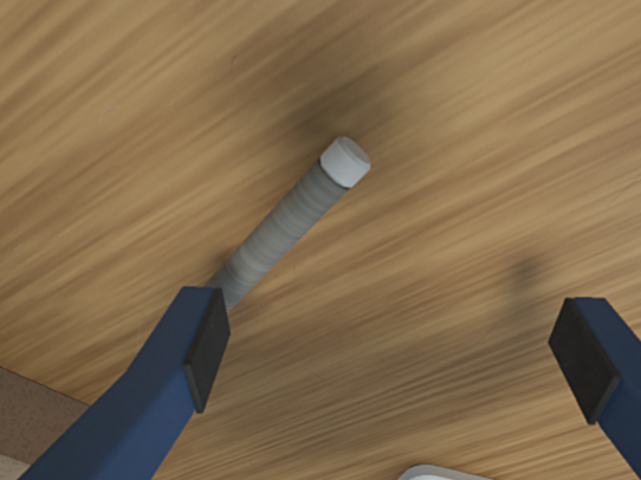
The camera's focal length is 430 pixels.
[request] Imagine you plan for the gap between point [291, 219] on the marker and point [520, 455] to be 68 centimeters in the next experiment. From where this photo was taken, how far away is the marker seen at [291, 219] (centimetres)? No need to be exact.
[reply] 12
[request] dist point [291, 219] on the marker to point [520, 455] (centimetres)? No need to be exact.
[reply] 17
